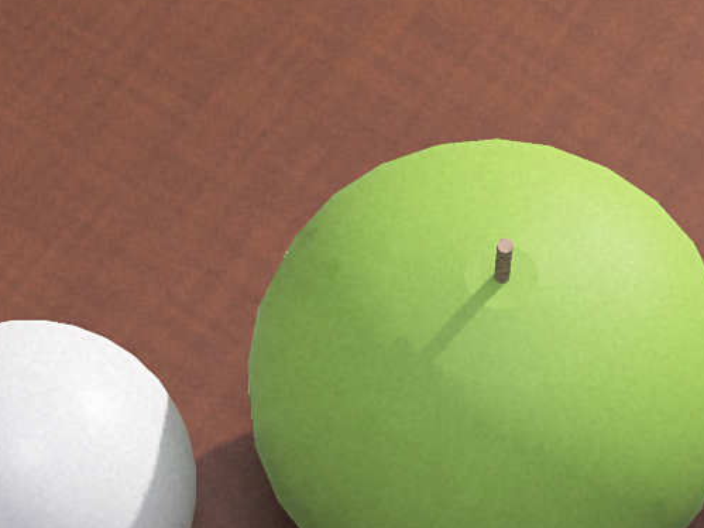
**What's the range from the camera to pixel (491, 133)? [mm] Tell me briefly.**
Approximately 630 millimetres.

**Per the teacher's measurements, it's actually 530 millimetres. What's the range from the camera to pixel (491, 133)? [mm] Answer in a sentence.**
The camera is 530 millimetres from pixel (491, 133).

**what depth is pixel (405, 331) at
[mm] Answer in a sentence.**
The camera is 446 millimetres from pixel (405, 331).

